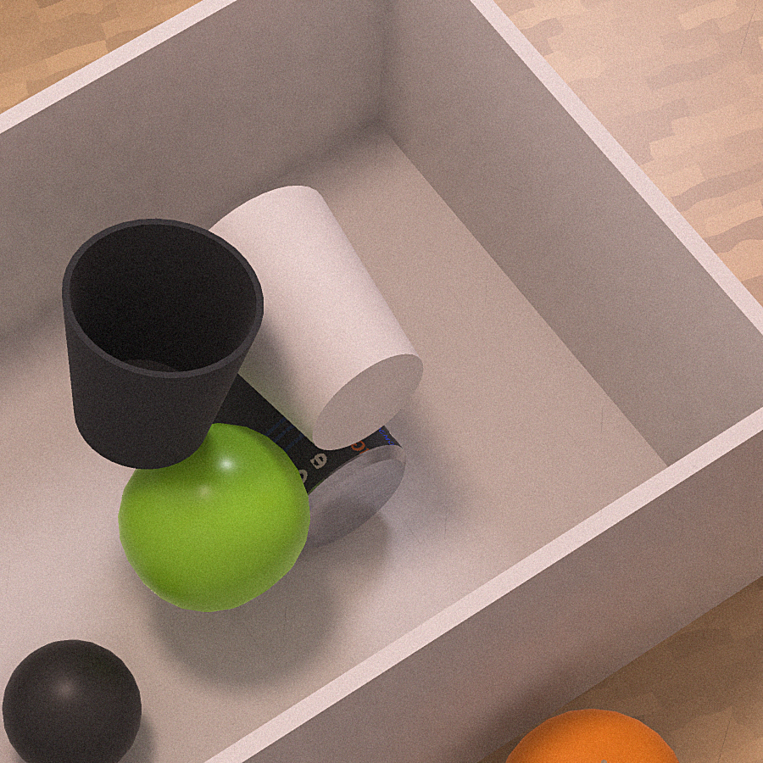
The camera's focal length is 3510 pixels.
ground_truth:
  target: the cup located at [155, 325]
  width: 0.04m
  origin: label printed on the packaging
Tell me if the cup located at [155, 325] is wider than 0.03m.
Yes.
